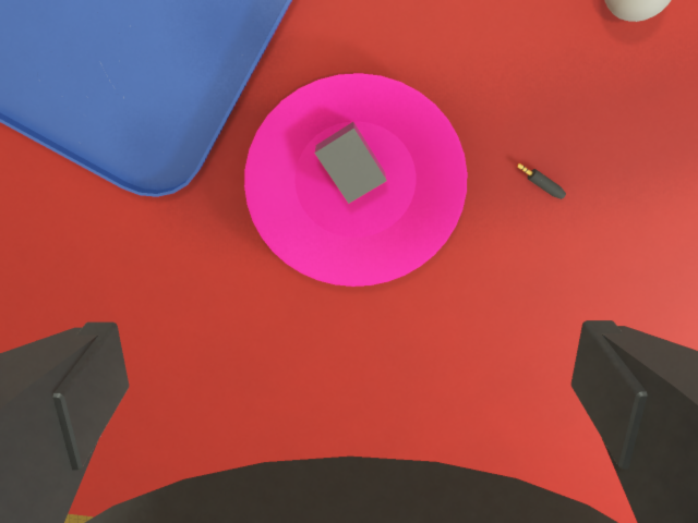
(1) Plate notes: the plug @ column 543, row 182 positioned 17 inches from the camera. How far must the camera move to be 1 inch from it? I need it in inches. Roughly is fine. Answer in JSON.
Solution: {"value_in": 16}
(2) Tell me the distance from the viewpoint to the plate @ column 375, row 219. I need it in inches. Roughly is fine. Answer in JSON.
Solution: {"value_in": 18}
